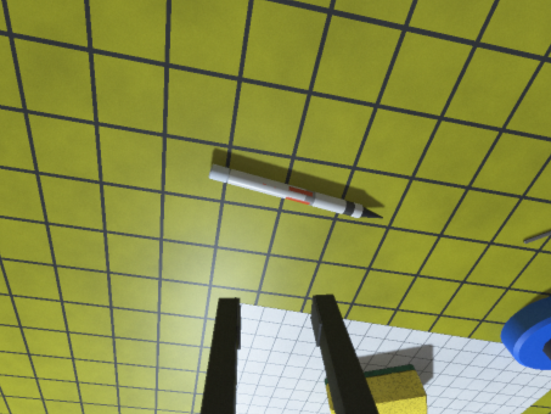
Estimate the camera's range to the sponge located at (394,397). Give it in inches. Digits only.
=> 12.9
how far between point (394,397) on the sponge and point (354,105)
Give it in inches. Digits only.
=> 11.9
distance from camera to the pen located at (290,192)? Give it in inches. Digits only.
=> 8.5
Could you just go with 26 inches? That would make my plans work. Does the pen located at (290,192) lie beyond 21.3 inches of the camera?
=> No
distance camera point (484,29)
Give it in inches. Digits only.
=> 7
